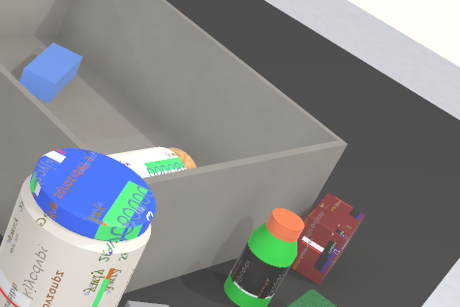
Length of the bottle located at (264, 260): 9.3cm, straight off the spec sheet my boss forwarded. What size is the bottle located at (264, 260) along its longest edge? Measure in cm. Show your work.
Physical size = 9.3 cm (from the question)
There's nothing to calculate: the length is 9.3 cm.
